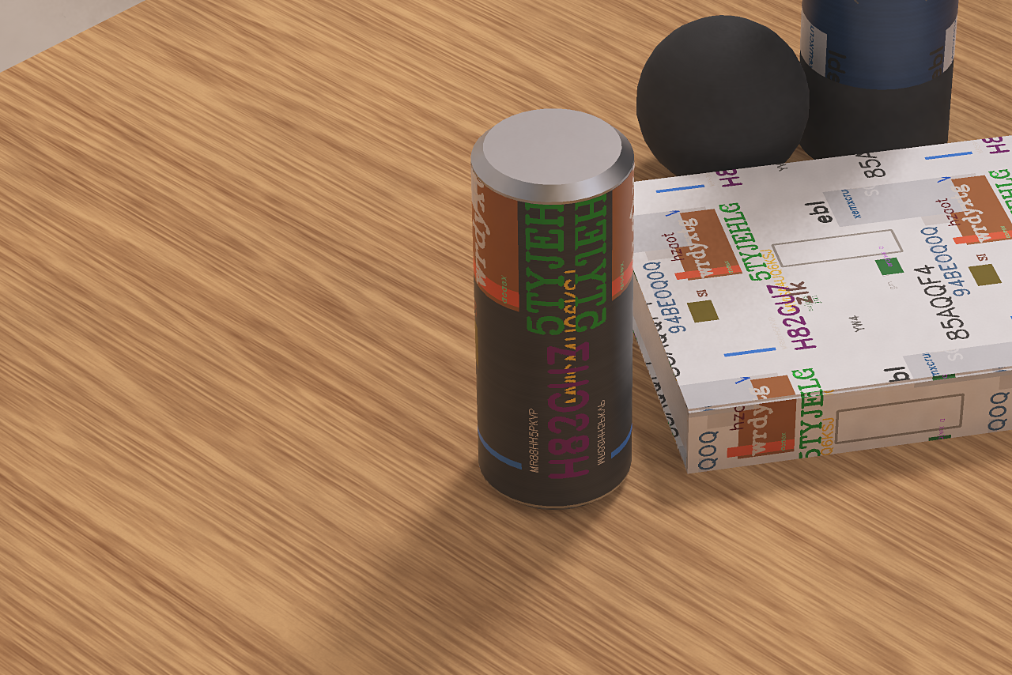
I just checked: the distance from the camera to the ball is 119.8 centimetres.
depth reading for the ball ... 119.8 centimetres
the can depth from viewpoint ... 103.9 centimetres
